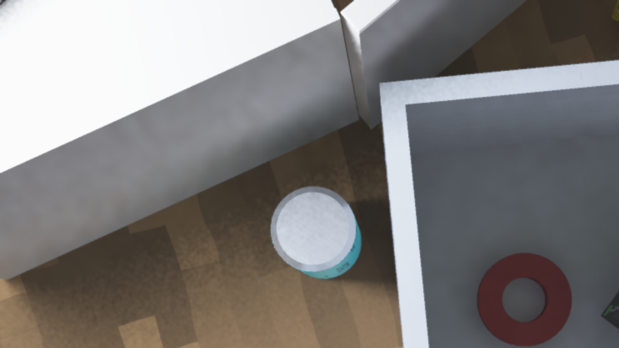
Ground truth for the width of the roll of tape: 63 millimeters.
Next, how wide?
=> 63 millimeters
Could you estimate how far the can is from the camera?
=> Approximately 799 millimeters
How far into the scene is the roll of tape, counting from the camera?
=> Approximately 906 millimeters
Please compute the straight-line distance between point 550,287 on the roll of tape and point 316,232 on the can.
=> Approximately 189 millimeters
